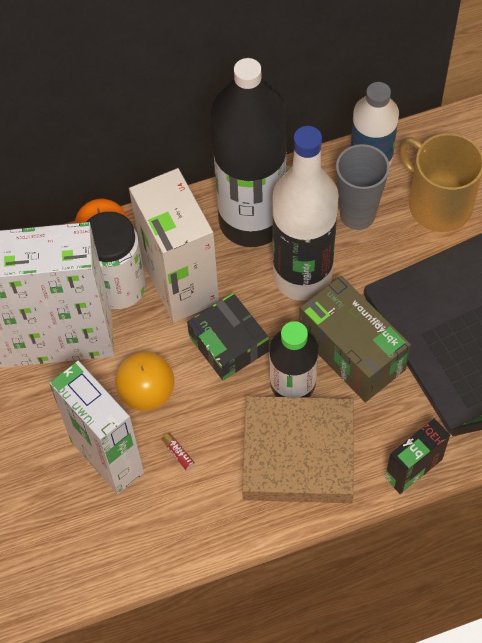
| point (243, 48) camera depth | 1.98 m |
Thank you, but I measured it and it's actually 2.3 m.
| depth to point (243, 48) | 2.3 m |
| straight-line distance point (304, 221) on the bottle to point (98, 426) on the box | 0.39 m |
